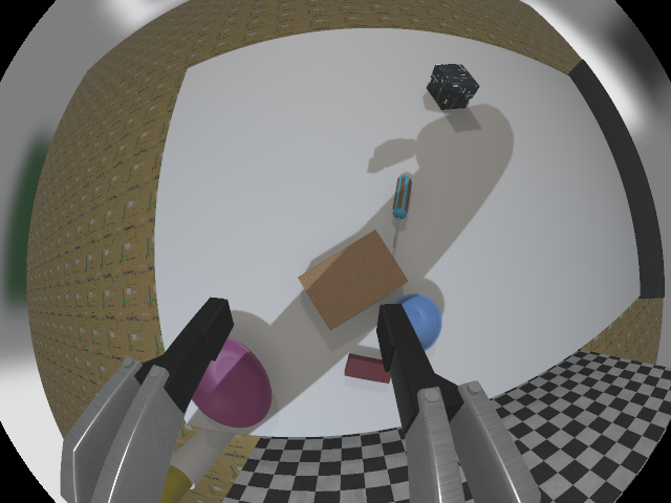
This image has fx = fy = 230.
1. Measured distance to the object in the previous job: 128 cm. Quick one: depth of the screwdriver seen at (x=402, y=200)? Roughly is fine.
It's 32 cm away.
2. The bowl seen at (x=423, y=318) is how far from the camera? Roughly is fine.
Roughly 31 cm from the viewpoint.
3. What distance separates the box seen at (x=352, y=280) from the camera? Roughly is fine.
29 cm or so.
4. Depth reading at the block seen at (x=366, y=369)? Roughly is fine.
Estimated at 29 cm.
